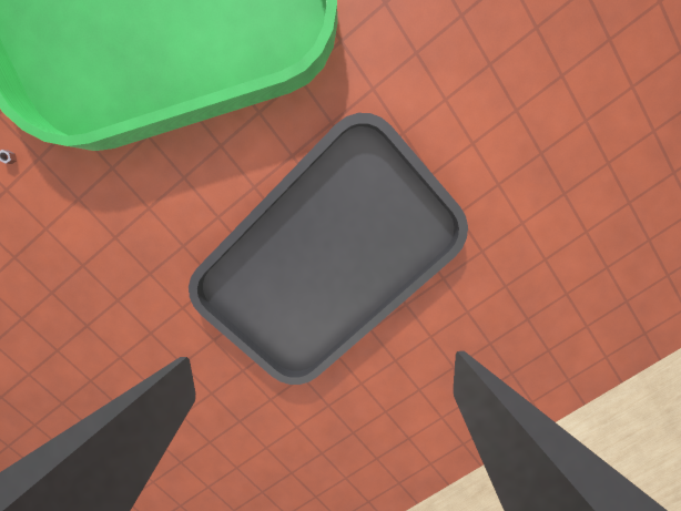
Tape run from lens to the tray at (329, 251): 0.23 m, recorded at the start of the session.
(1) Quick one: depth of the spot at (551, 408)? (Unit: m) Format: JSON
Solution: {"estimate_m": 0.266}
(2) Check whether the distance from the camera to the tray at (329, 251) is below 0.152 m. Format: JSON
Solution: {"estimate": false}
